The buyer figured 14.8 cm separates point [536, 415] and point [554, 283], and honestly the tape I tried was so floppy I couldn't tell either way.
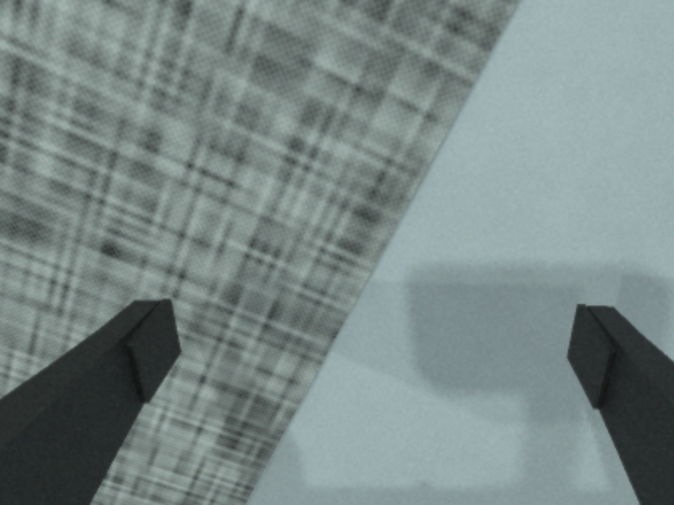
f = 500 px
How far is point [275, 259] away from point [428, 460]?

around 9 cm

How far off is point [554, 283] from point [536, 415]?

around 4.9 cm

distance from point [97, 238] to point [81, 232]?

around 0.4 cm

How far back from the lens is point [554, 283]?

around 13.4 cm

